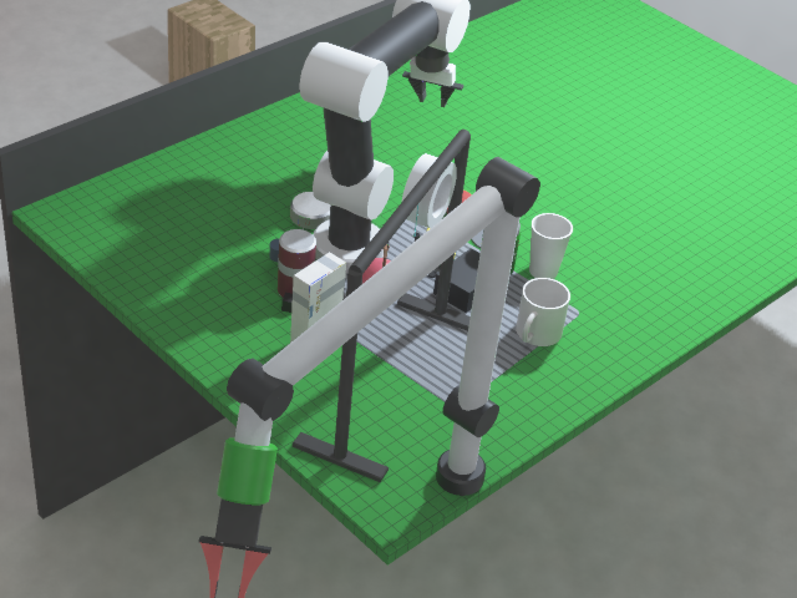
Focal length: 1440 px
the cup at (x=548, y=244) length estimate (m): 0.12
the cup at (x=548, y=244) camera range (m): 2.66
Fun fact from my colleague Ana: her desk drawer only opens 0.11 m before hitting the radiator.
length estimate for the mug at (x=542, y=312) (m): 0.12
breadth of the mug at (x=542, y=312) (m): 0.08
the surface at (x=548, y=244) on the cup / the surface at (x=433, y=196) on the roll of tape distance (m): 0.41
